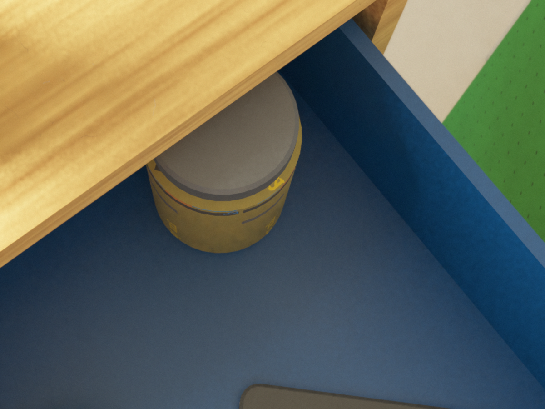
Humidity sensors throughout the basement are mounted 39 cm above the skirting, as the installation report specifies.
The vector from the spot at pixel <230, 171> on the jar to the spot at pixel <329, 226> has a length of 13.6 cm.
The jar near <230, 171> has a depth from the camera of 40.1 cm.
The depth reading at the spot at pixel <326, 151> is 53.5 cm.
